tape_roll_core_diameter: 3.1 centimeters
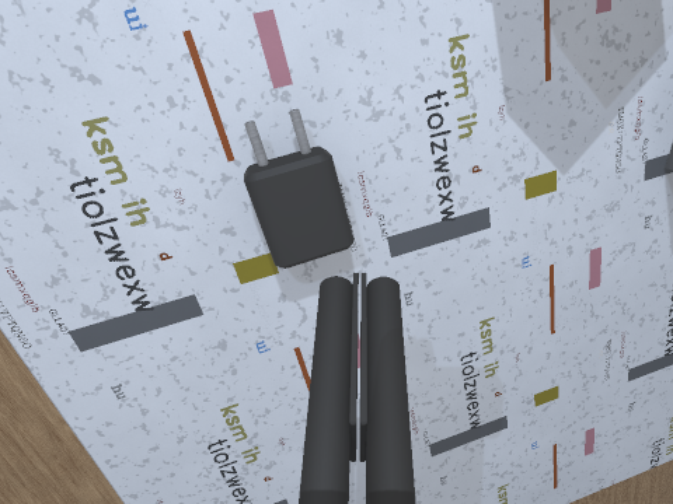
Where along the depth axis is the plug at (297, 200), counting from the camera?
Somewhere near 18.6 centimeters.

